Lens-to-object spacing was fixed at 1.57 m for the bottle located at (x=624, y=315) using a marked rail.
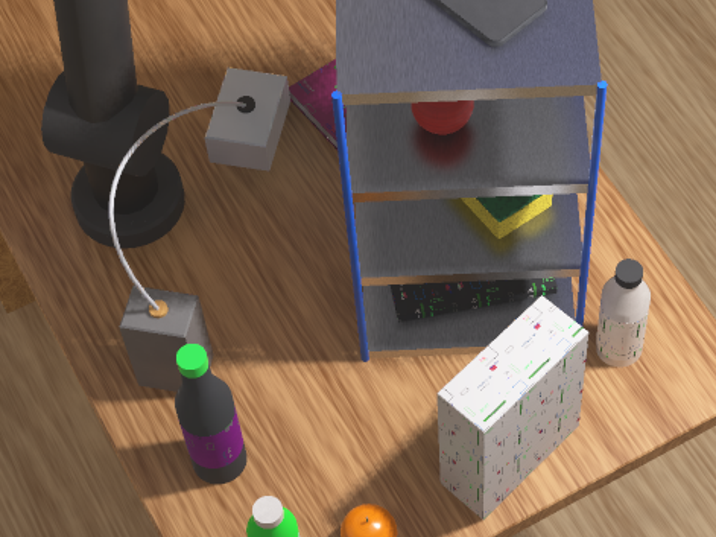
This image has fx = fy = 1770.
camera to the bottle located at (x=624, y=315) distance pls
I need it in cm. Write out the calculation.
Distance from the camera: about 157.0 cm (your figure)
No estimate is needed, so the answer is 157.0 cm.
